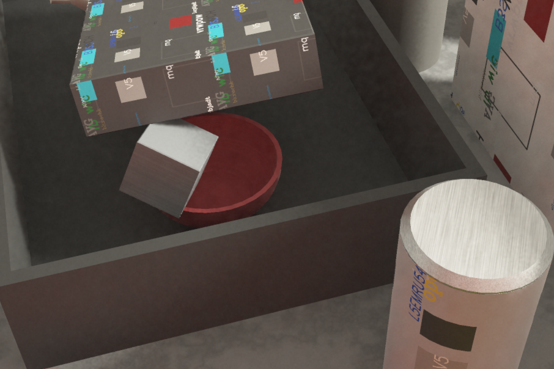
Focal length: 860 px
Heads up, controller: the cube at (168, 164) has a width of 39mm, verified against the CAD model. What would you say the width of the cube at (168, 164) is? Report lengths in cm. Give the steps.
Actual size = 3.9 cm (your figure)
There's nothing to calculate: the width is 3.9 cm.
